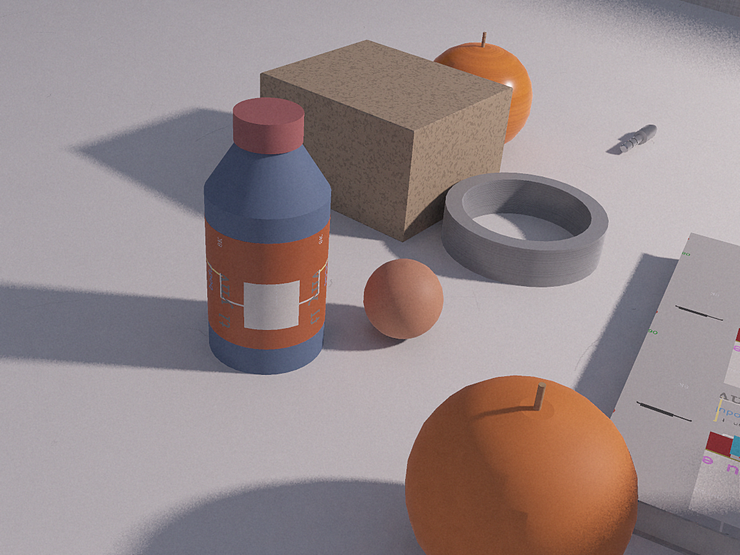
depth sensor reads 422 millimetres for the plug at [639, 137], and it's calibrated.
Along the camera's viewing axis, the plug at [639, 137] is 422 millimetres out.
